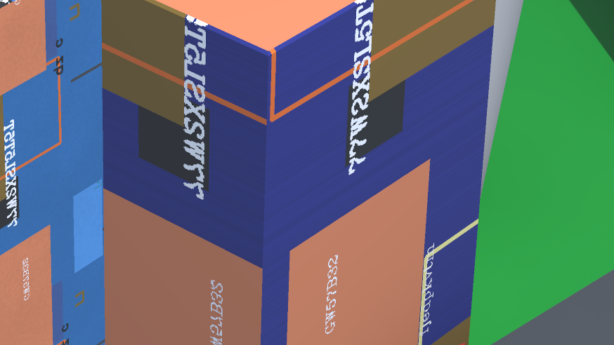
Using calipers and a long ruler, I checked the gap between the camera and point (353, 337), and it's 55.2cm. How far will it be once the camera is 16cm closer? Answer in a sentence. Going by the figure you gave, it's 39.2cm.
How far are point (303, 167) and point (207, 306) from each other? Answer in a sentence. I get 3.8cm.
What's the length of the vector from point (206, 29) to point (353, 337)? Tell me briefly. 8.7cm
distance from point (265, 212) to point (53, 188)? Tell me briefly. Straight line: 6.9cm.
